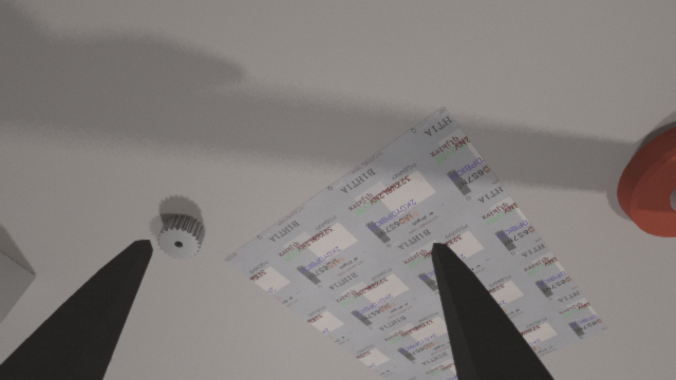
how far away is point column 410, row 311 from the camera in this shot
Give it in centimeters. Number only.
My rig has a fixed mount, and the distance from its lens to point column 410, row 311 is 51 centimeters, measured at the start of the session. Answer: 51
